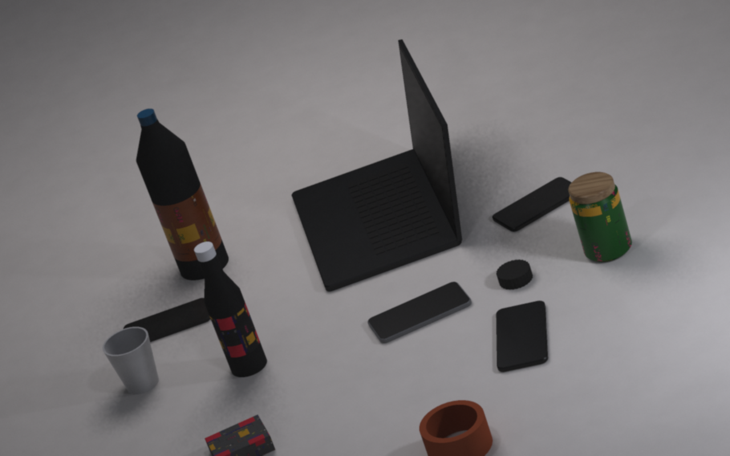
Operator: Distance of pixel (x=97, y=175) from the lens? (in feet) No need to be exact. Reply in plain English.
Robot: The camera is separated from pixel (x=97, y=175) by 14ft.
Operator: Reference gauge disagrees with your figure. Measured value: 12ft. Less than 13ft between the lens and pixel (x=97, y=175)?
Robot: Yes
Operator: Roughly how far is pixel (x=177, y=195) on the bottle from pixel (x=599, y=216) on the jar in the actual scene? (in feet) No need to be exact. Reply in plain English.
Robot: Pixel (x=177, y=195) on the bottle and pixel (x=599, y=216) on the jar are 2ft apart.
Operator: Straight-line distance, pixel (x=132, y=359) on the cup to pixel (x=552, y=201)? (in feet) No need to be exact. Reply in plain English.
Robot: Taking depth into account, pixel (x=132, y=359) on the cup and pixel (x=552, y=201) are 2ft apart.
